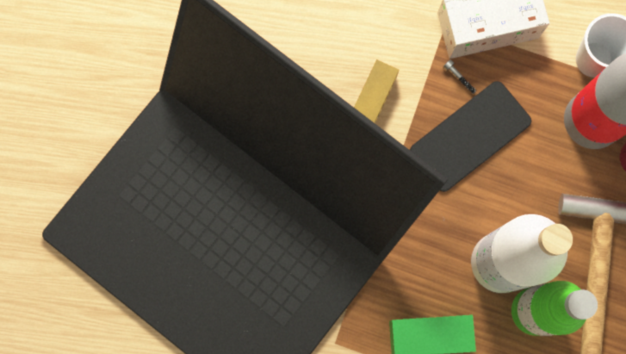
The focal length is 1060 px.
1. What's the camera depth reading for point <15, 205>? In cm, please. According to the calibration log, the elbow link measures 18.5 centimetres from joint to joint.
133.9
